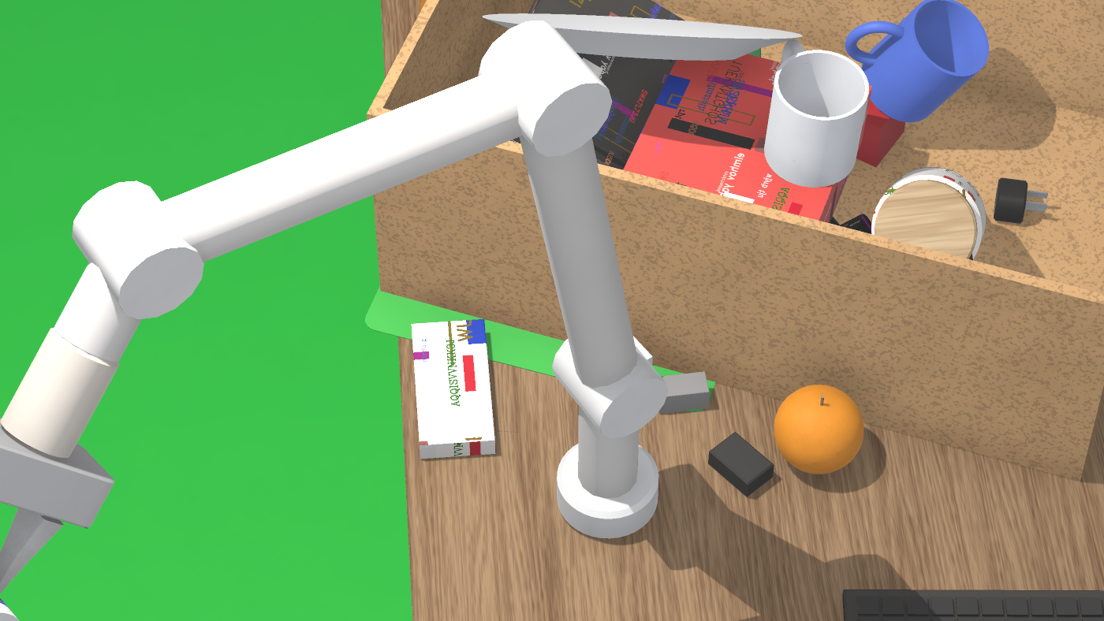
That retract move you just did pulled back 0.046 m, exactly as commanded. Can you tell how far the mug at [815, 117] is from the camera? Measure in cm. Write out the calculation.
Physical size ≈ 7.3 cm
Endpoints: (770, 107), (862, 125)
Size in the image = sqrt((862 - 770)^2 + (125 - 107)^2) = 94 px
Focal length ≈ 2860 px
Distance from the camera = focal length * physical size / size in the image = 2860 * 7.3 / 94 = 222.1 cm
